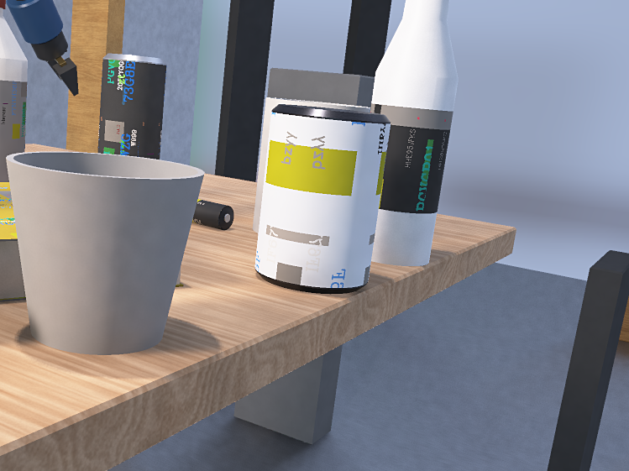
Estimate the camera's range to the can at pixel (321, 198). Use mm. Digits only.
457

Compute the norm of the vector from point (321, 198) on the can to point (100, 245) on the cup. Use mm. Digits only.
180

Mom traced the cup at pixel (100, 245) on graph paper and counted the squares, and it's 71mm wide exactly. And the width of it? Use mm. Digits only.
71

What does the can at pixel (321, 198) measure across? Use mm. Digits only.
71

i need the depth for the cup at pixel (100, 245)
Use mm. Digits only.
319

